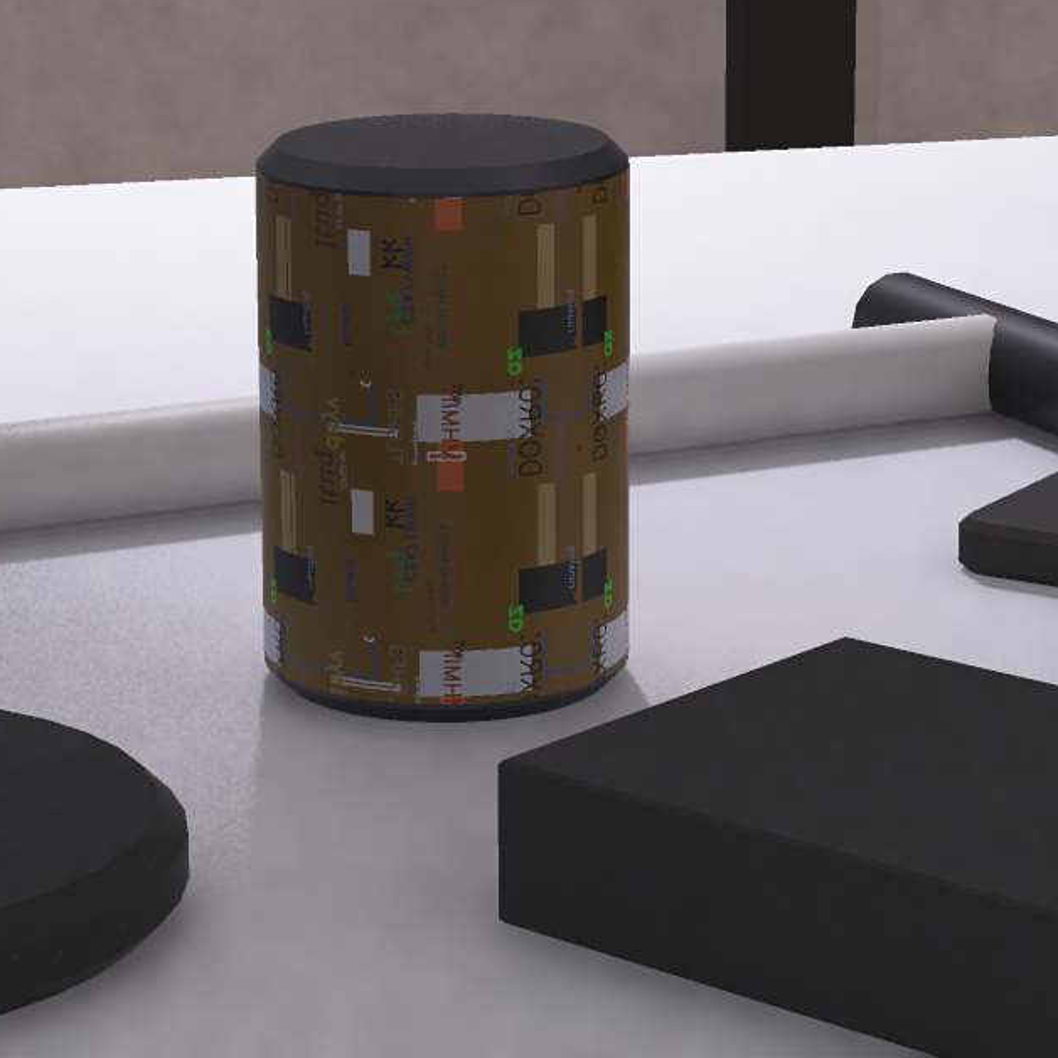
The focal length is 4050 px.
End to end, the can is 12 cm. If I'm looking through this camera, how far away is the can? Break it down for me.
True span = 12.0 cm (your figure)
Edge pixels: (442, 113), (442, 721)
Apparent span = 721 − 113 = 608 px
Distance = focal length × true span ÷ apparent span = 4050 × 12.0 ÷ 608 = 79.9 cm
